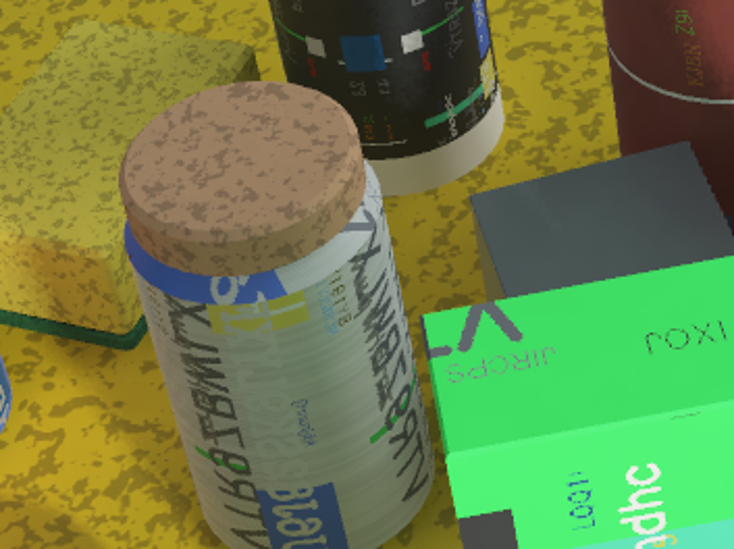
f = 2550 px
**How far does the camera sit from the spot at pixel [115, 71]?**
79 centimetres

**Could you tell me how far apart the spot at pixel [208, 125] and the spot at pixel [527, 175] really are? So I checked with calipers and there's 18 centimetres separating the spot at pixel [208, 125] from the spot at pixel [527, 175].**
18 centimetres

